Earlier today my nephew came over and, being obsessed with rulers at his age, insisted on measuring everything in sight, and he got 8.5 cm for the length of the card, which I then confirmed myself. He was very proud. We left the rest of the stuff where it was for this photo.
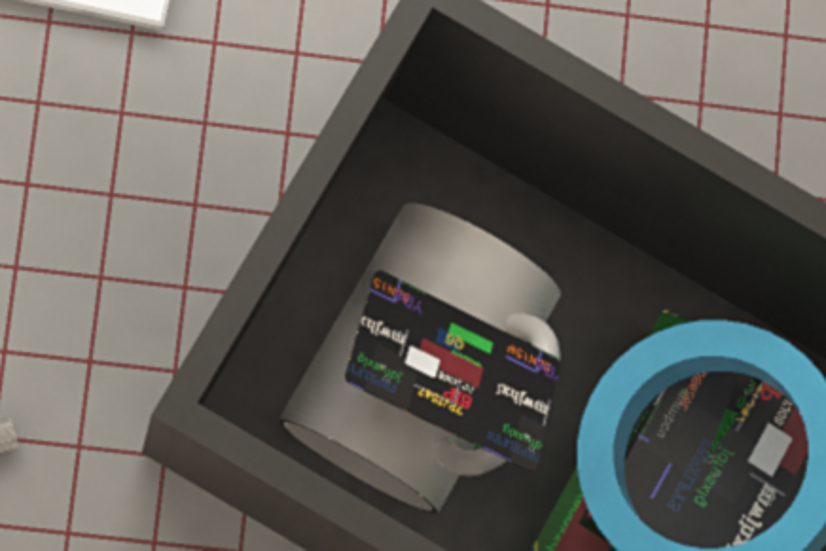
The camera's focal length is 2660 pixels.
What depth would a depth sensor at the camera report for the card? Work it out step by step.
Actual size = 8.5 cm (as stated)
Edges: (360, 325), (548, 415)
Apparent size = sqrt((548 - 360)^2 + (415 - 325)^2) = 208 px
Distance = focal length * actual size / apparent size = 2660 * 8.5 / 208 = 108.7 cm
